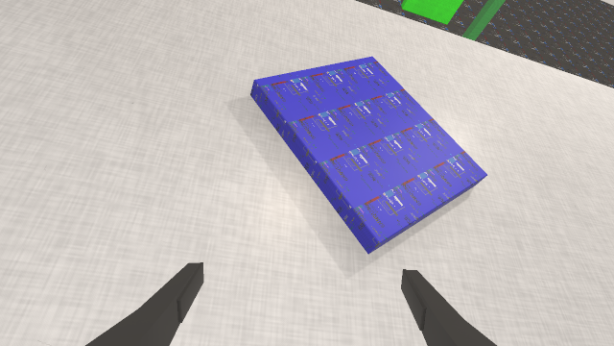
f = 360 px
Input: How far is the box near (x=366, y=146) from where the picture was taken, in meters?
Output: It's about 0.361 metres away.
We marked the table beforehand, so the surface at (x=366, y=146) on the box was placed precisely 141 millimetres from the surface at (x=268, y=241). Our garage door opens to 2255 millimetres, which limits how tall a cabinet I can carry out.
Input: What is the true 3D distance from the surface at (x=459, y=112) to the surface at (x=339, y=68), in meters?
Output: 0.187 metres
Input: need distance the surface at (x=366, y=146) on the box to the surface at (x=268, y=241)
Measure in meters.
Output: It comes to 0.141 metres.
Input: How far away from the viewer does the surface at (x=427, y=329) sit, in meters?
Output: The camera is 0.129 metres from the surface at (x=427, y=329).
